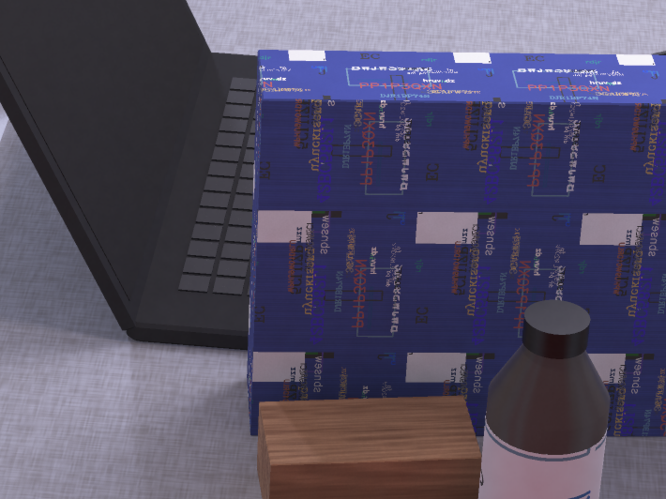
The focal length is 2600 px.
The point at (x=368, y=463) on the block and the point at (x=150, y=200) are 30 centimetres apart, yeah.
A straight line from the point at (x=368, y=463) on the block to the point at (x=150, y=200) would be 30 centimetres long.
